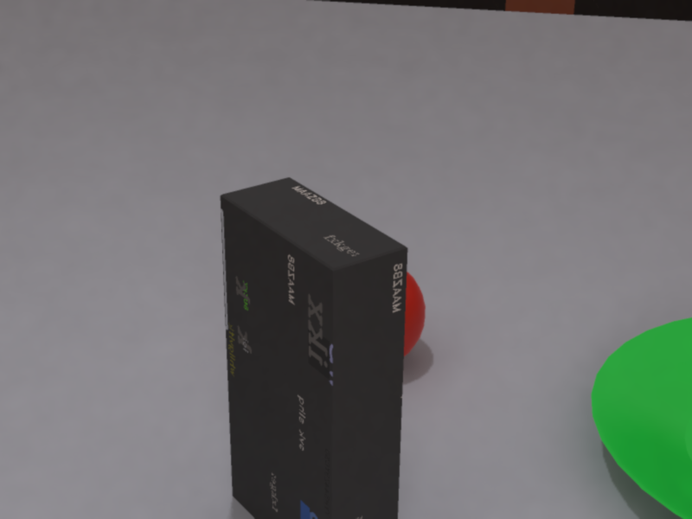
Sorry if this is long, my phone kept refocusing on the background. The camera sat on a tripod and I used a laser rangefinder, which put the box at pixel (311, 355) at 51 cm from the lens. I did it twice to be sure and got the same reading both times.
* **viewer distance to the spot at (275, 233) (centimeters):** 50.9
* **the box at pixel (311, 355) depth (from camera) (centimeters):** 51
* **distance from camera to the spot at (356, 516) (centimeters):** 54.2
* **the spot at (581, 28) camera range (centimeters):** 141.4
